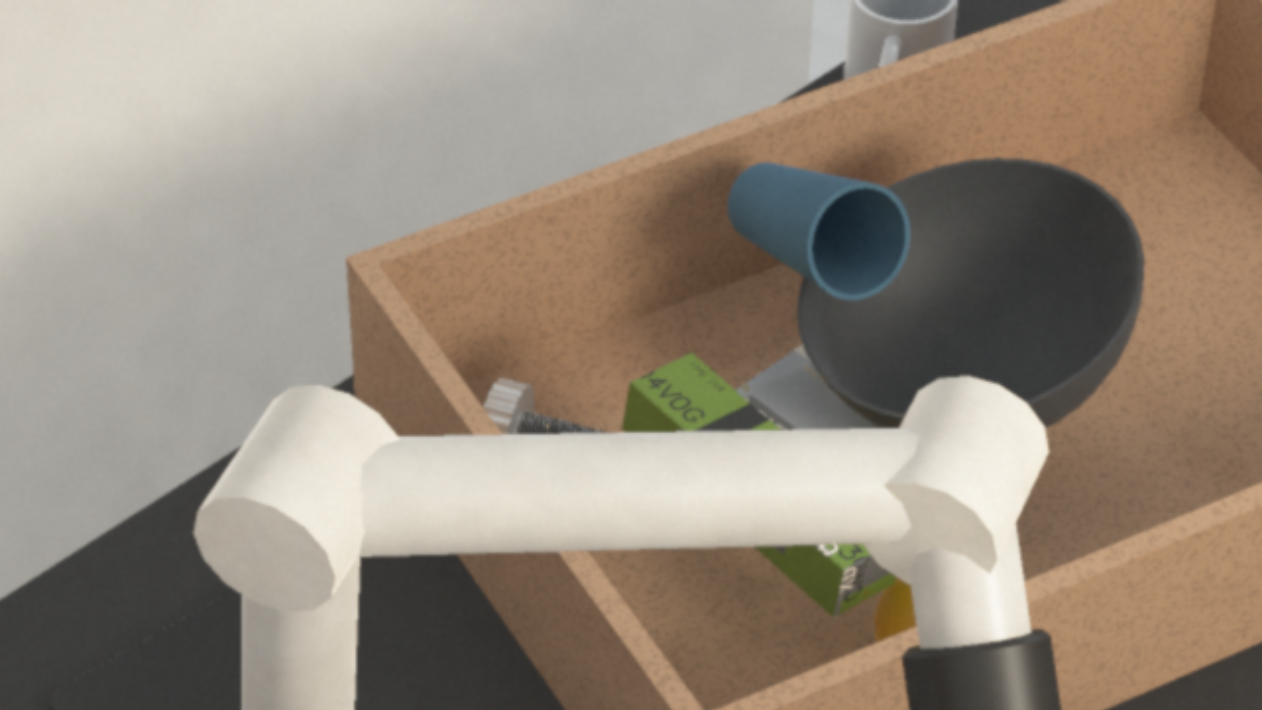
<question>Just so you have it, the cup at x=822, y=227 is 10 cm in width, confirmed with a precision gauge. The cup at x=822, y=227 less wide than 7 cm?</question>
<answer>no</answer>
